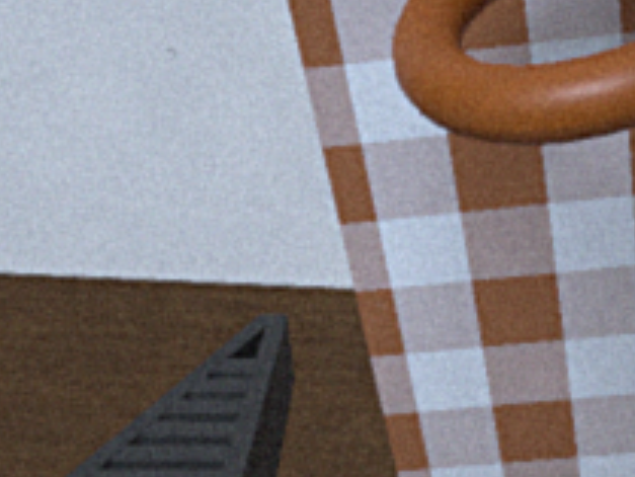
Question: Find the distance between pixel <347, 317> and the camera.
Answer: 137 cm

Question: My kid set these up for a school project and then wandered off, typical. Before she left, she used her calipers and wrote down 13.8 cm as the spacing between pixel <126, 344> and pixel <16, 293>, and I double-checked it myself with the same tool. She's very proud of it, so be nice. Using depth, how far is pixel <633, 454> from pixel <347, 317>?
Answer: 109.7 cm

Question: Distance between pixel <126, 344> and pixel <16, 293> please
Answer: 13.8 cm

